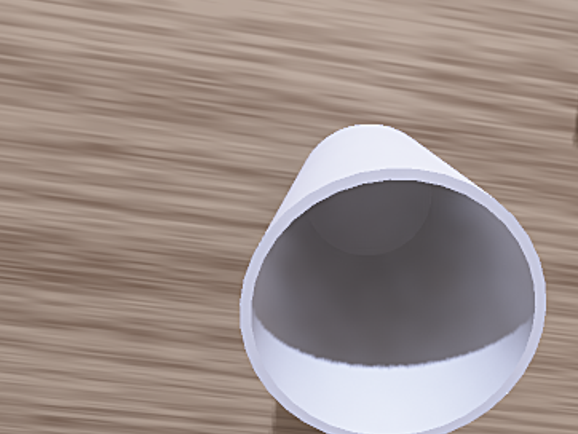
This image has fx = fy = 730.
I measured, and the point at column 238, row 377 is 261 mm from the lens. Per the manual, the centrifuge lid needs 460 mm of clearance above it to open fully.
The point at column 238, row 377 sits 261 mm from the camera.
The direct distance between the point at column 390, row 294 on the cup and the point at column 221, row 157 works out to 69 mm.
